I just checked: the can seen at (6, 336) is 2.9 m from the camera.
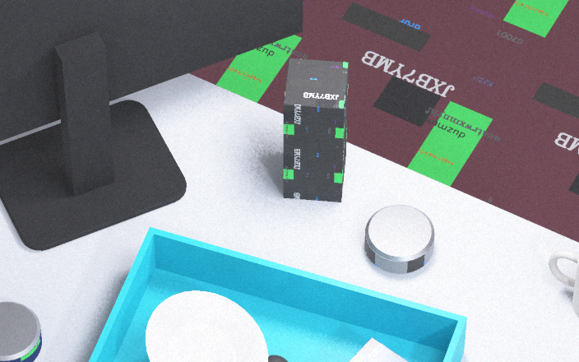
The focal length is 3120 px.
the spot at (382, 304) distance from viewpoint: 2.9 m
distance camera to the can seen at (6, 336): 2.9 m
